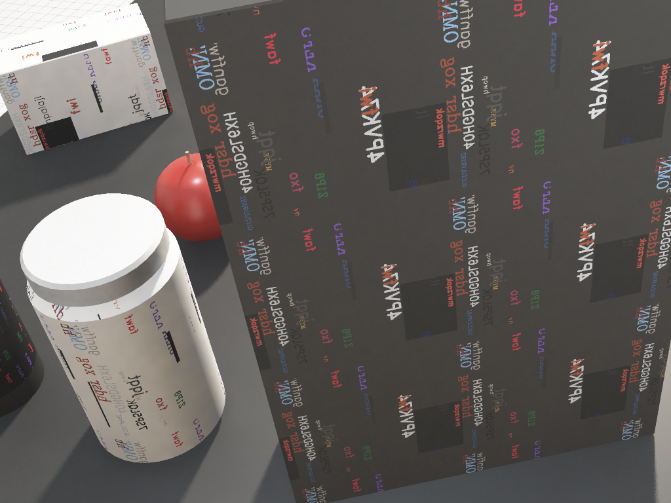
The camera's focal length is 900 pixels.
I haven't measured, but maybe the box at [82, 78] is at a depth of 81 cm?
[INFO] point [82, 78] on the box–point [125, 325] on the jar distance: 37 cm
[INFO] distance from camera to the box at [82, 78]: 74 cm
